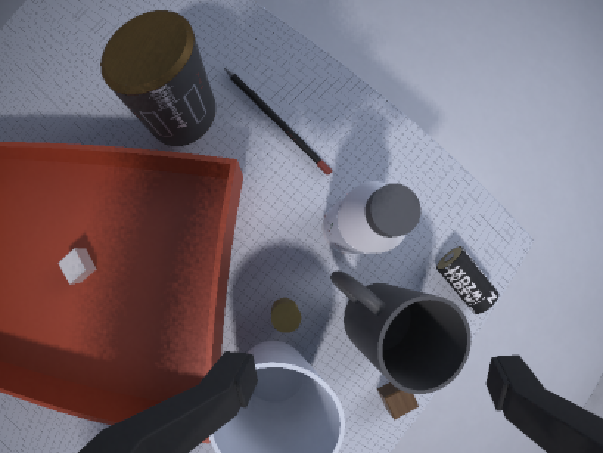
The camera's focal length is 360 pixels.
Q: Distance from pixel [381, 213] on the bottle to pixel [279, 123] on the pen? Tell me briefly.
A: 16.8 centimetres or so.
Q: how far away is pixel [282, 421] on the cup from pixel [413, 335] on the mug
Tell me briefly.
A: Somewhere around 14 centimetres.
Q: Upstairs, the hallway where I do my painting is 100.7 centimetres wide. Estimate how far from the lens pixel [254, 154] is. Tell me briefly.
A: 32.6 centimetres.
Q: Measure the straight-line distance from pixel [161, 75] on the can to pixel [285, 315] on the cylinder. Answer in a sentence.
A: My estimate is 19.5 centimetres.
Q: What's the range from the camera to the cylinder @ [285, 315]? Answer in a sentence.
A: It's about 28 centimetres away.
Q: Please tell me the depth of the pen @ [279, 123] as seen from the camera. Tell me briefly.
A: Looks like 32.4 centimetres.
